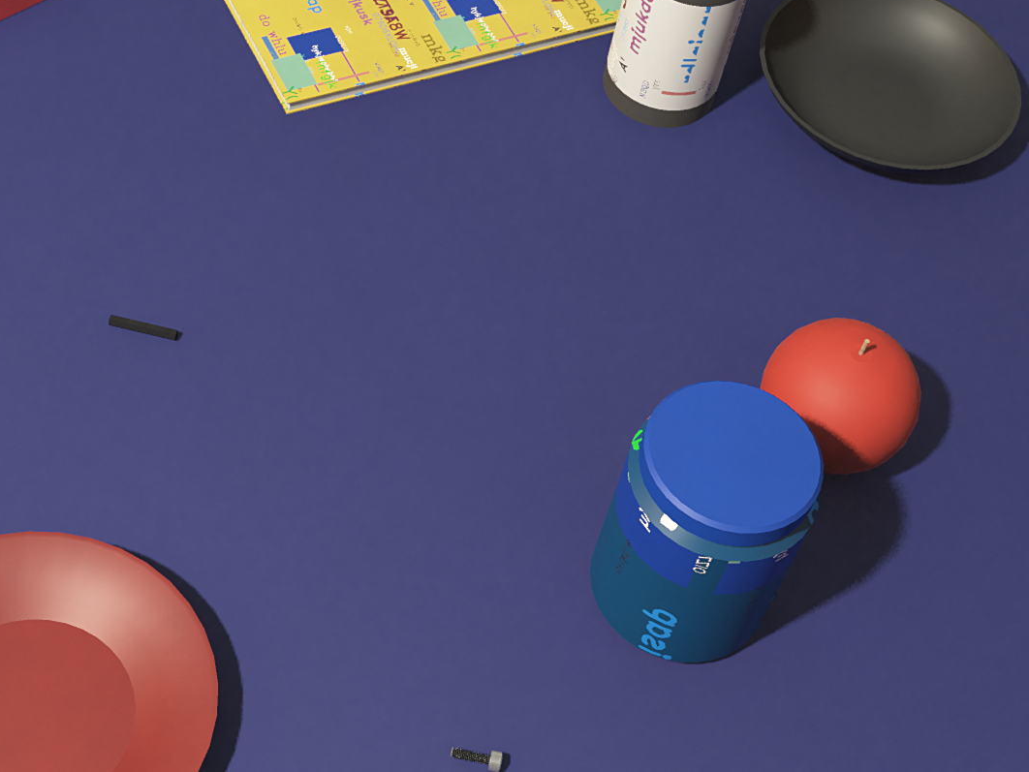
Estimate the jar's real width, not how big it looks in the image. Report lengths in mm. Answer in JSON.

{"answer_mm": 84}

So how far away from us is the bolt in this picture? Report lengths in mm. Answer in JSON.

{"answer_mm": 837}

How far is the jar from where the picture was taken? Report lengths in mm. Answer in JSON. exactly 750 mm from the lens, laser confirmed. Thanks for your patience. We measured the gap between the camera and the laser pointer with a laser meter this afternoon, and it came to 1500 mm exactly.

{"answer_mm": 750}

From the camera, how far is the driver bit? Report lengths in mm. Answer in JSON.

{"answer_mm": 912}

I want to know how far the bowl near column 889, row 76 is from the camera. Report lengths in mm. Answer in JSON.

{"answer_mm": 1089}

